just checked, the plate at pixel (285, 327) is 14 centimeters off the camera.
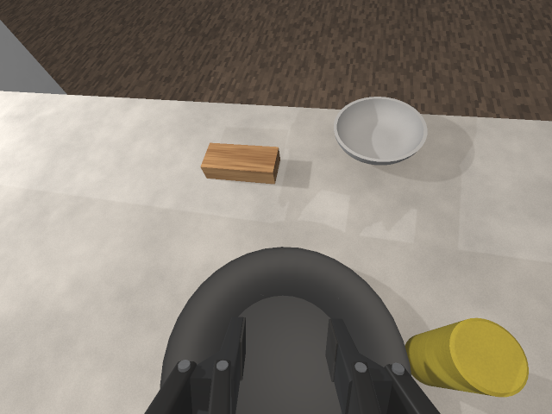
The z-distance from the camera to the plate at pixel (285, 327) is 14 centimeters.
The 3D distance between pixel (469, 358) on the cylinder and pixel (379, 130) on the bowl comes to 15 centimeters.
